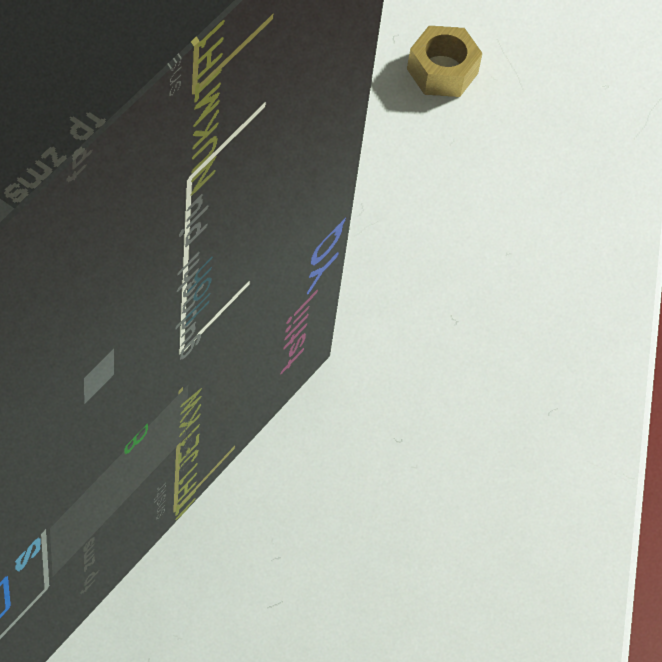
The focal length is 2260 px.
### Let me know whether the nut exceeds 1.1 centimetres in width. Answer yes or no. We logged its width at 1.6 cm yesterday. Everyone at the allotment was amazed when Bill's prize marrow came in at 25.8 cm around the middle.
yes

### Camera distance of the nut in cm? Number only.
51.8

